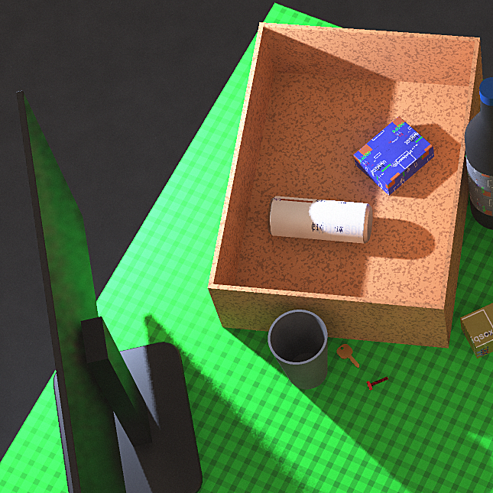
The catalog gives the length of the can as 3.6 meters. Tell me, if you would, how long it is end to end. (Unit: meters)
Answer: Roughly 0.14 meters. The 3.6 meters figure must have the wrong number or unit.
